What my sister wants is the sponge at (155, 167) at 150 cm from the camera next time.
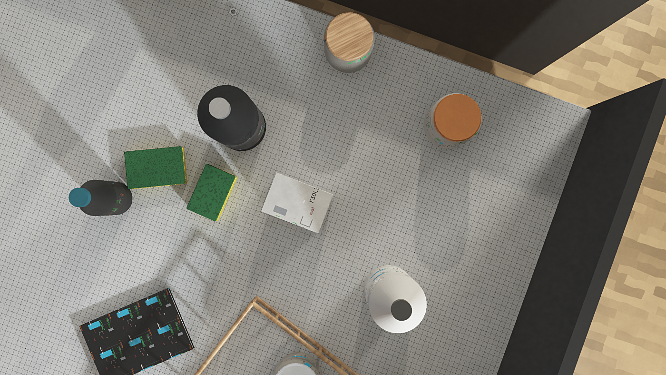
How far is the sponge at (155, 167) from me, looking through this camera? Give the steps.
True size ≈ 6.7 cm
Opposite edges: (153, 148), (157, 186)
Size in the image = sqrt((157 - 153)^2 + (186 - 148)^2) = 38 px
Focal length ≈ 870 px
Depth = focal length * true size / size in the image = 870 * 6.7 / 38 = 153.4 cm
